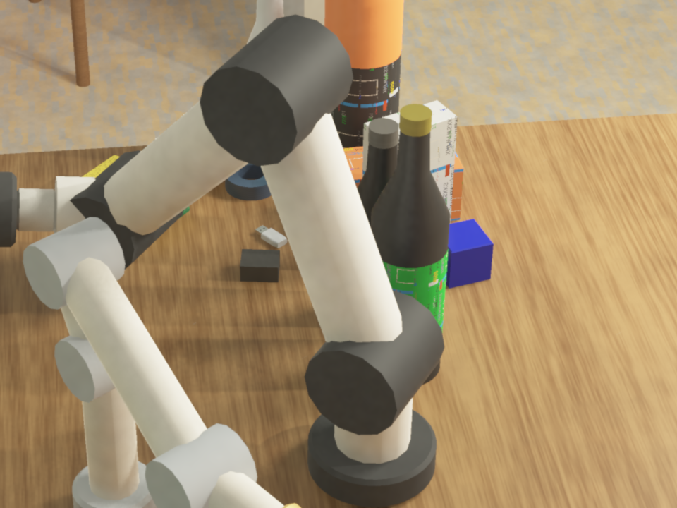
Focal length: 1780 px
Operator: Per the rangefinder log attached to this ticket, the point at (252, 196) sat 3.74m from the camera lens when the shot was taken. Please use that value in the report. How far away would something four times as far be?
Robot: 14.96m.
